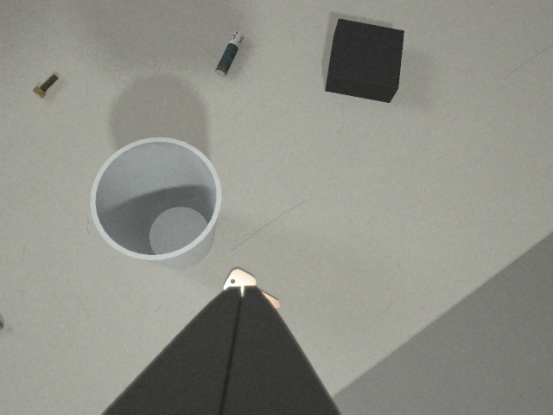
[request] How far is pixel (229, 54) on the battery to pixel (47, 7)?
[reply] Approximately 180 millimeters.
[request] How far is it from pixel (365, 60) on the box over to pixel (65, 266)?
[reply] It's about 306 millimeters.
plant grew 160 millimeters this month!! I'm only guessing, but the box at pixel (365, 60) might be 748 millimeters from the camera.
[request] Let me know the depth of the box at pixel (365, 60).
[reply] Roughly 407 millimeters from the viewpoint.
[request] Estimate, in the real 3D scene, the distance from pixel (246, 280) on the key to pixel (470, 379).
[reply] My estimate is 1023 millimeters.
